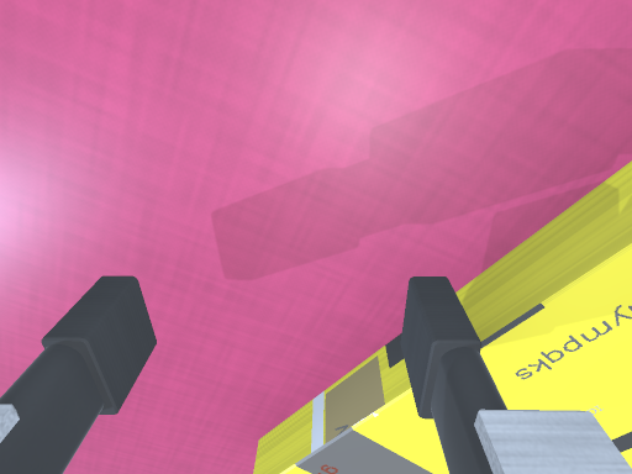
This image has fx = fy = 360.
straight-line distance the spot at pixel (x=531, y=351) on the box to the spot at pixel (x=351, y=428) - 66 mm
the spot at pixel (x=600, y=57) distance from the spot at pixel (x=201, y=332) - 151 mm
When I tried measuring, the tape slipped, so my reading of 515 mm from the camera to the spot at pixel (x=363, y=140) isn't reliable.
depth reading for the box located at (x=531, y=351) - 106 mm
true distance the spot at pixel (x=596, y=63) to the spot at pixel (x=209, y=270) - 126 mm
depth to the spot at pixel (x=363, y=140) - 101 mm
